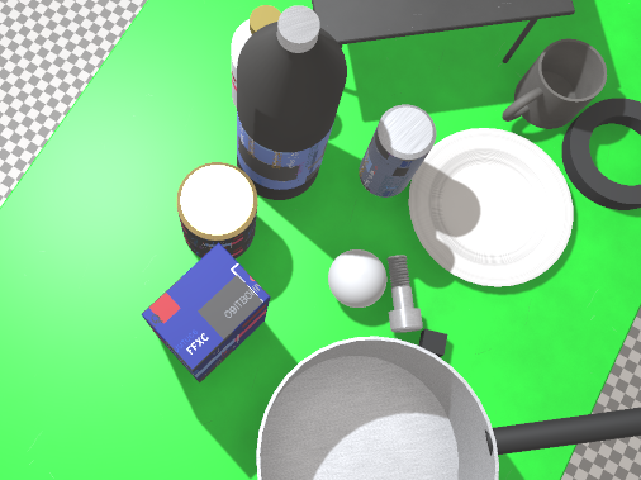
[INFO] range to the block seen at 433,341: 86.3 cm
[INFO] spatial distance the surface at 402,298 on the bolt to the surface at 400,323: 2.6 cm
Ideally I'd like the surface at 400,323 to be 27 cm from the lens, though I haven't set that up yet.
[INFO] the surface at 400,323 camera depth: 85.3 cm
